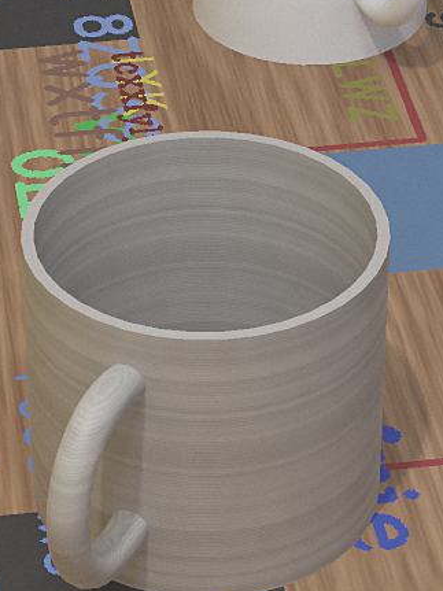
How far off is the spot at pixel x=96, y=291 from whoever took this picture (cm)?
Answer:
approximately 74 cm
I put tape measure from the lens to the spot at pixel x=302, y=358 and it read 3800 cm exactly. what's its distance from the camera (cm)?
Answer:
About 66 cm, going by the photo. Is 3800 cm a typo?
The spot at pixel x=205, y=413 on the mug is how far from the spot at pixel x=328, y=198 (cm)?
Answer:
approximately 8 cm
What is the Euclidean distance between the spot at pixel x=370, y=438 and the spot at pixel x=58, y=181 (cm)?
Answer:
approximately 10 cm
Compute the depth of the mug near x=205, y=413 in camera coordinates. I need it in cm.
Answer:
approximately 67 cm
